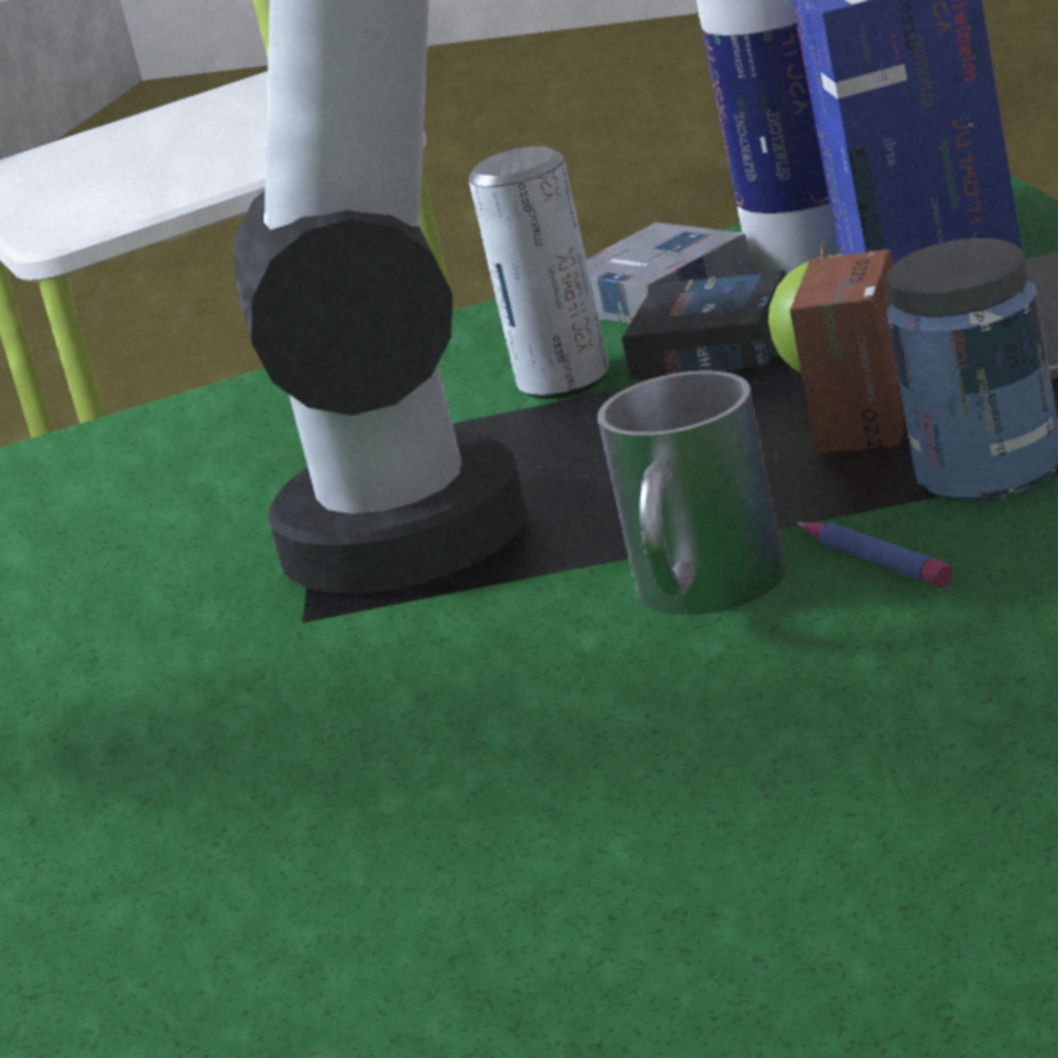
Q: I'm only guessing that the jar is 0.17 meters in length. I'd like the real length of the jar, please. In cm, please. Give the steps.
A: Depth ≈ 132.6 cm
Edges: (951, 242), (994, 500)
Size in the image = √((994 - 951)² + (500 - 242)²) = 262 px
Focal length ≈ 2840 px
True size = depth · size in the image / focal length = 132.6 · 262 / 2840 = 12.2 cm
